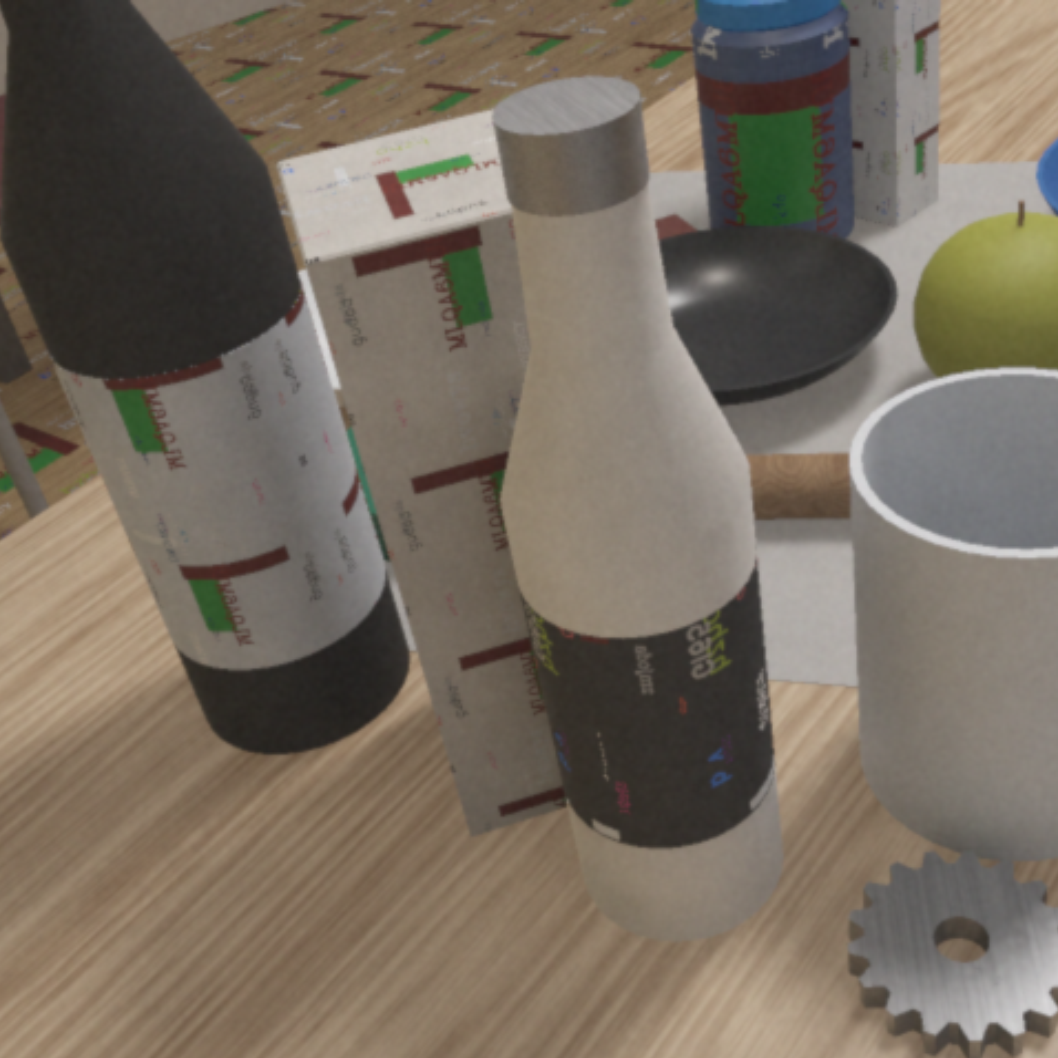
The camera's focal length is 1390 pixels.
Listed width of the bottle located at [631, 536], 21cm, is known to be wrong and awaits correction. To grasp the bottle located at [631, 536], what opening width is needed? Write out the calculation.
Distance ≈ 32.3 cm
Edge pixels: (505, 520), (752, 497)
Size in pixels = sqrt((752 - 505)^2 + (520 - 497)^2) = 248 px
True size = distance * size in pixels / focal length = 32.3 * 248 / 1390 = 5.8 cm
